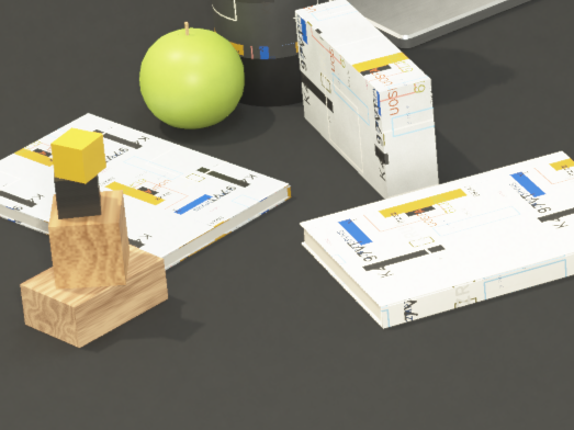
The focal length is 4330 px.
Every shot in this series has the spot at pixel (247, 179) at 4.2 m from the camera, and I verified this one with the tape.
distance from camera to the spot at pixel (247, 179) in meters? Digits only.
4.2
